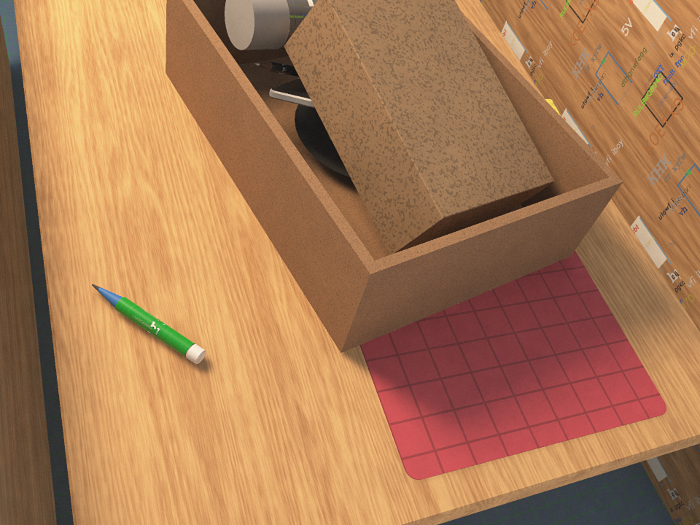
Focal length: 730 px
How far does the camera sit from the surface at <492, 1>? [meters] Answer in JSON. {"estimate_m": 1.65}
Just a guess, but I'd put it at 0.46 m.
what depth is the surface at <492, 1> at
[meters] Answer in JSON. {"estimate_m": 1.65}
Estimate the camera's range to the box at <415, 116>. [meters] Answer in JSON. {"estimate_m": 0.66}
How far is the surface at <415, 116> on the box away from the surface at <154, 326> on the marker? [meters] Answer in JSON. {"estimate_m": 0.3}
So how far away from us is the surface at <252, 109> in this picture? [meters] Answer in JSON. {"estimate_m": 0.66}
